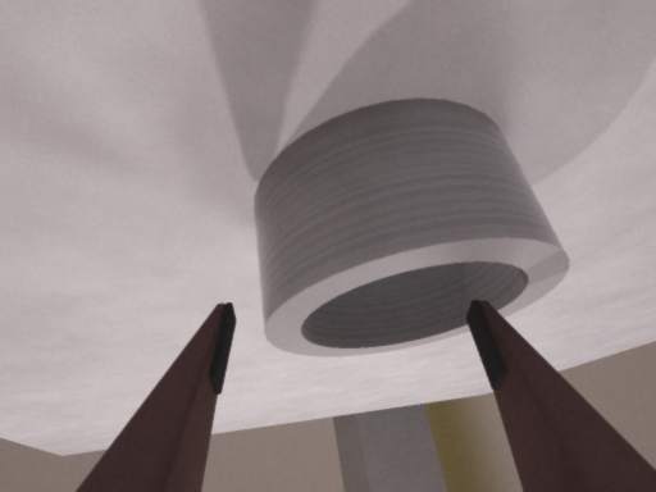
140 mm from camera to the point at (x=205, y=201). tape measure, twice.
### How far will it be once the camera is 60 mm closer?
80 mm

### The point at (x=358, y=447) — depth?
2628 mm

